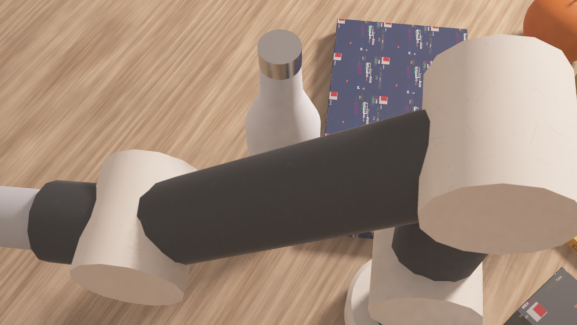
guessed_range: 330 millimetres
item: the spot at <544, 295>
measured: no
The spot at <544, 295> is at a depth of 411 millimetres.
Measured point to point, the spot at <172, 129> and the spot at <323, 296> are 235 millimetres apart.
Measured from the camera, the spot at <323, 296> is 597 millimetres away.
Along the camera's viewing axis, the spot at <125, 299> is 468 millimetres out.
